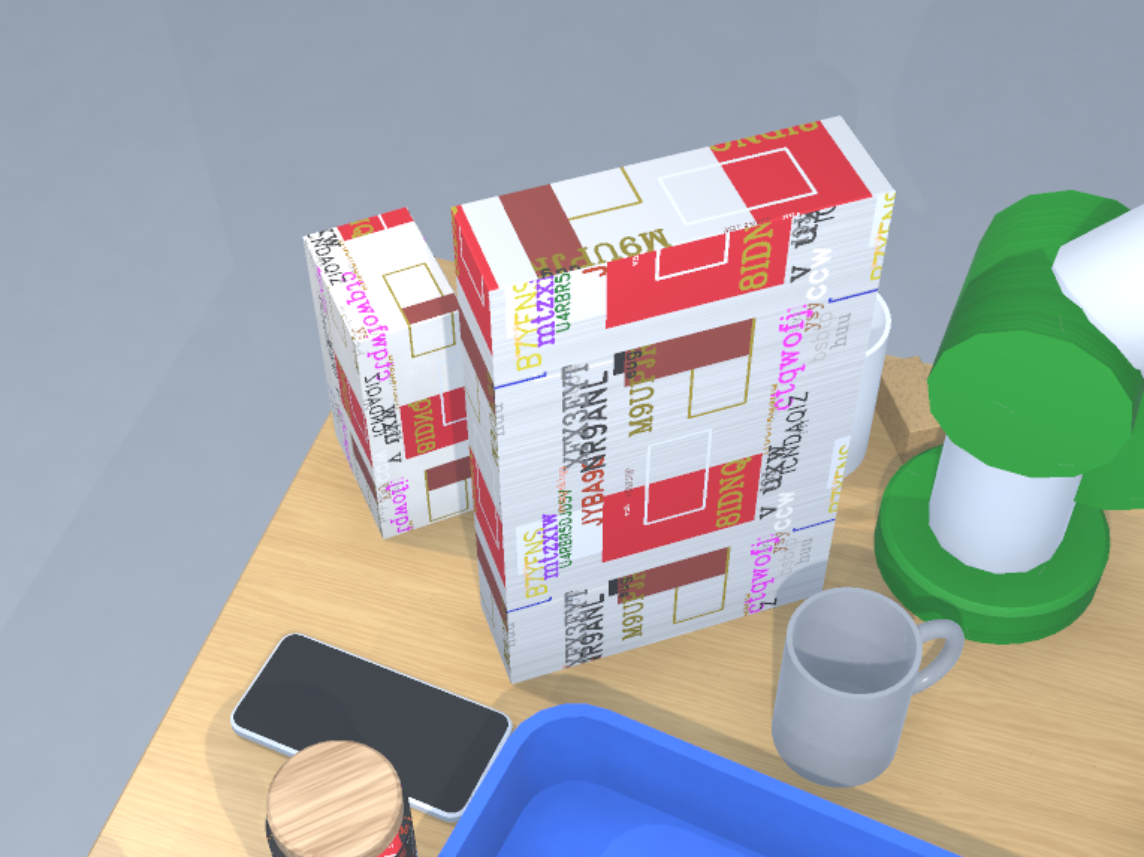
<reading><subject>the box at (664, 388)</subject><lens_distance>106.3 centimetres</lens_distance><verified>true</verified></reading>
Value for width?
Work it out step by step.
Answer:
Distance from the camera ~ 106.3 cm (given)
Endpoints: (470, 448), (865, 355)
Span in the image = sqrt((865 - 470)**2 + (448 - 355)**2) = 406 px
Focal length ~ 1700 px
Actual span = distance from the camera * span in the image / focal length = 106.3 * 406 / 1700 = 25.4 cm
